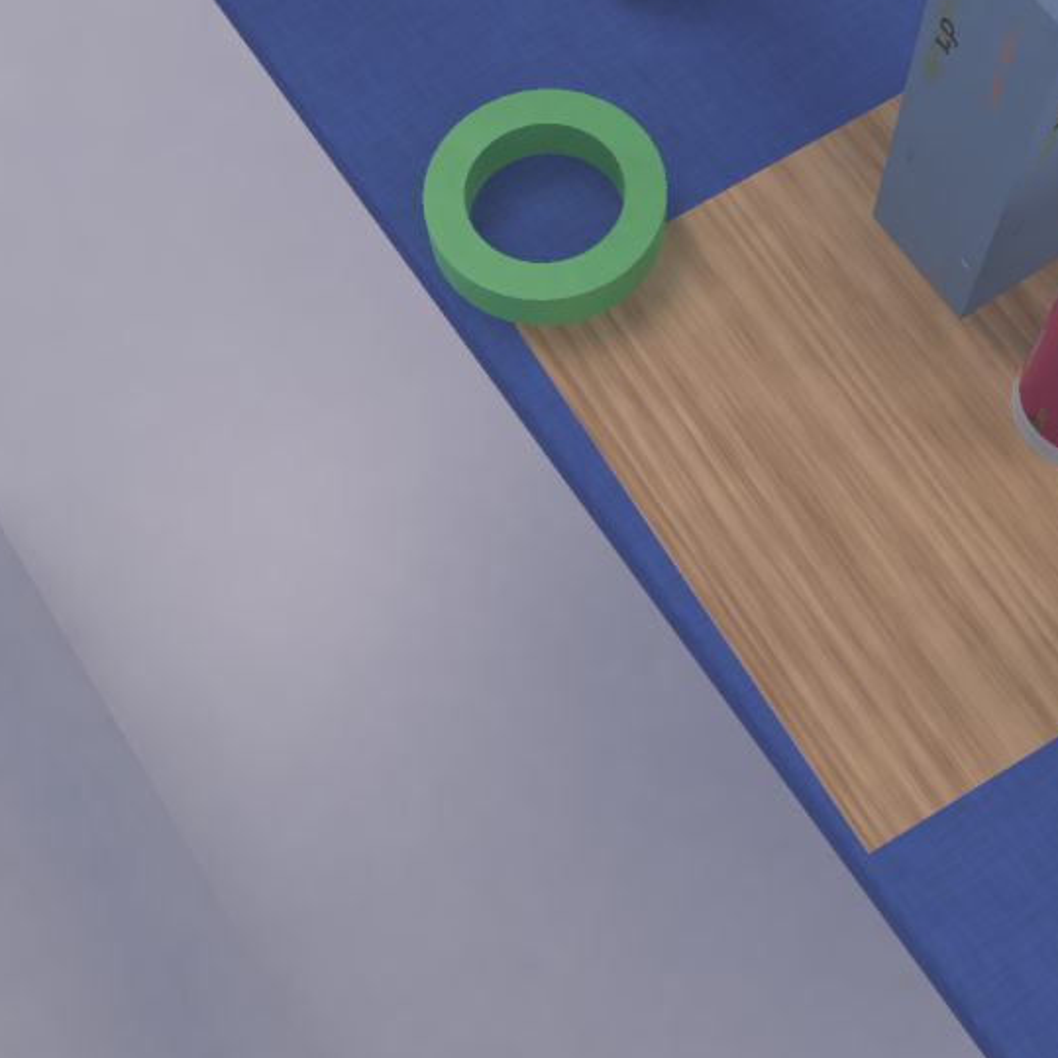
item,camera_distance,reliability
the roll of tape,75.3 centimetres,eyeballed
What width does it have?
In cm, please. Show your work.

Depth ≈ 73.1 cm
Endpoints: (424, 207), (664, 207)
Apparent size = 664 - 424 = 240 px
Focal length ≈ 1560 px
True size = depth × apparent size / focal length = 73.1 × 240 / 1560 = 11.2 cm
